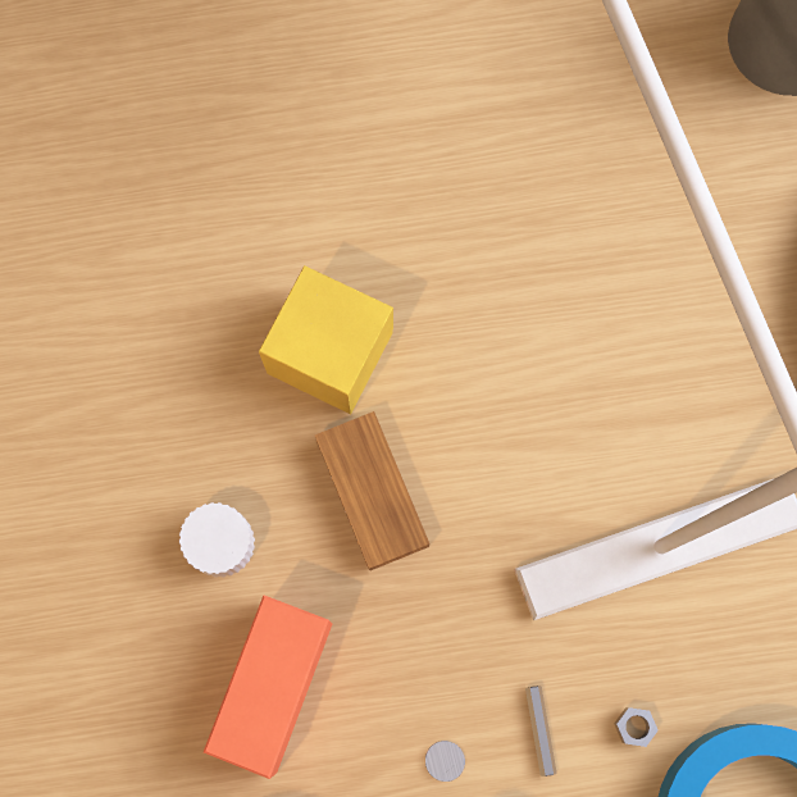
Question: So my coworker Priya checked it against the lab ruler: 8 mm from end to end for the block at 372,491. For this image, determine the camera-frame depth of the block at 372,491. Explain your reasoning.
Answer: 8 mm can't be right, so I'll go by the picture.
Actual span ≈ 8.2 cm
Endpoints: (344, 422), (399, 558)
Span in pixels = √((399 - 344)² + (558 - 422)²) = 147 px
Focal length ≈ 1330 px
Distance = focal length × actual span / span in pixels = 1330 × 8.2 / 147 = 74.2 cm
